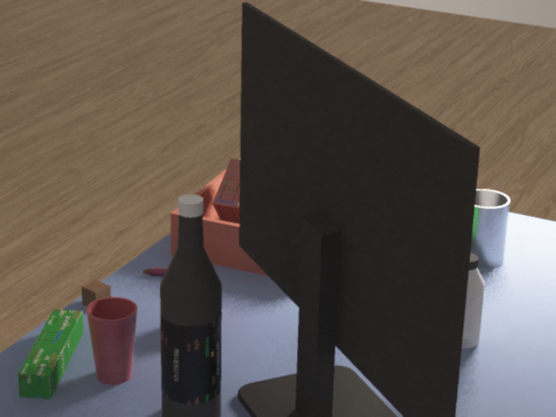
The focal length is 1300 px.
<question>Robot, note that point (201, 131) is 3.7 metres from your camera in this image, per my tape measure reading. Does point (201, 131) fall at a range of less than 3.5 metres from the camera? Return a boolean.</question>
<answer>False</answer>
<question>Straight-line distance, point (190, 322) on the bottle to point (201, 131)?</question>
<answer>2.5 metres.</answer>
